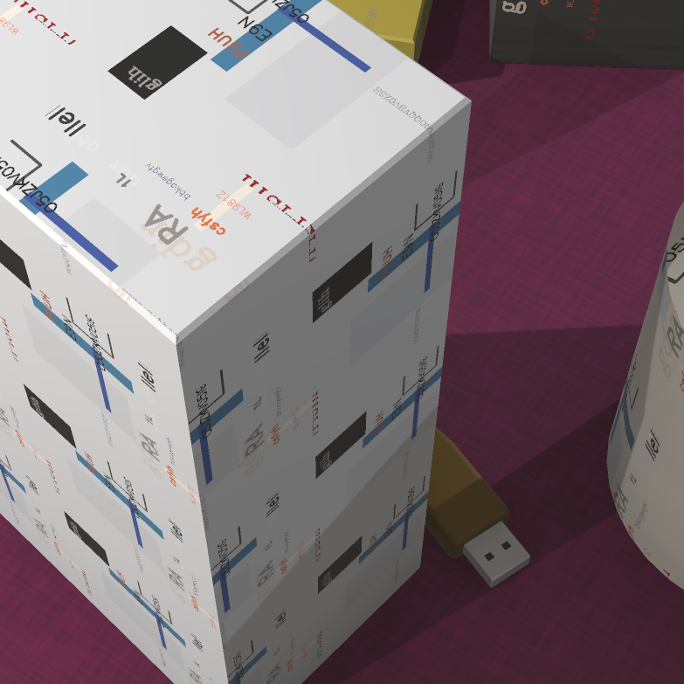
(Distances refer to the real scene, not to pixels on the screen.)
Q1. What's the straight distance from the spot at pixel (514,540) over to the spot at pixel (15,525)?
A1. 12.6 centimetres.

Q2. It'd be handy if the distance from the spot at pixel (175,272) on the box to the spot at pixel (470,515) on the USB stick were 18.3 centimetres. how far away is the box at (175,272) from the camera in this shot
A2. 23.1 centimetres.

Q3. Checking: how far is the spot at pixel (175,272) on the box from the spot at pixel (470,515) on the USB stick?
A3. 18.2 centimetres.

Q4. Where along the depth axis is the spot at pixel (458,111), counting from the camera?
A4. 24.9 centimetres.

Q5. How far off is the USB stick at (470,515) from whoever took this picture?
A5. 39.5 centimetres.

